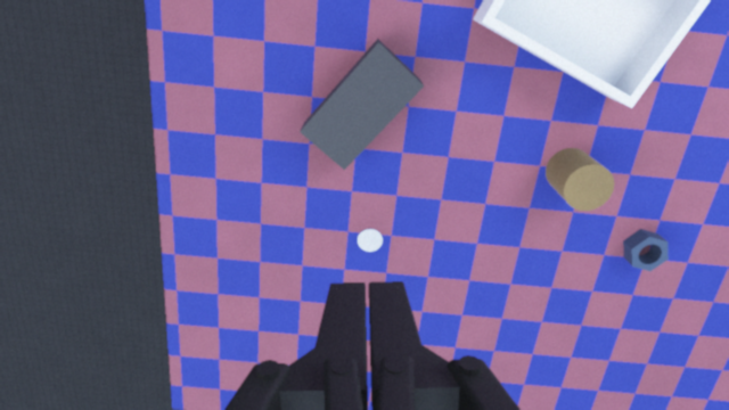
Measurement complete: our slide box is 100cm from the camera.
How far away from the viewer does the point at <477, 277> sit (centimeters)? 48.9
